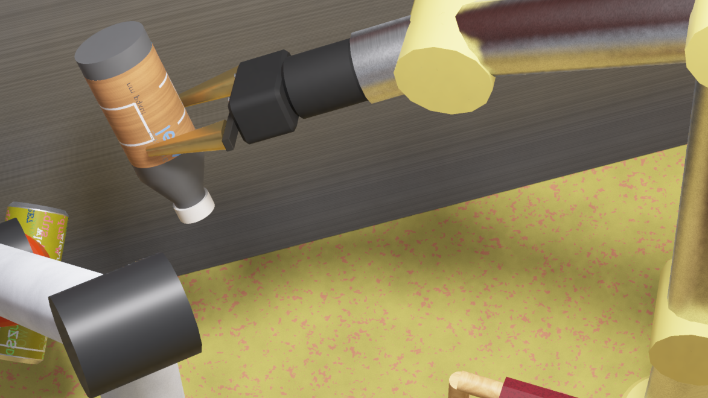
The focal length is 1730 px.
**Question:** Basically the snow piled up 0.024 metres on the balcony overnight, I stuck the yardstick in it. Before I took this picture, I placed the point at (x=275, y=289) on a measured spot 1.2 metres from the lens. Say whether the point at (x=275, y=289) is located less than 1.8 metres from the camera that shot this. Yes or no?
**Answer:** yes

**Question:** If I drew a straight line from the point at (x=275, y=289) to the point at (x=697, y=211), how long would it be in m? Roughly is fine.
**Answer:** 0.4 metres

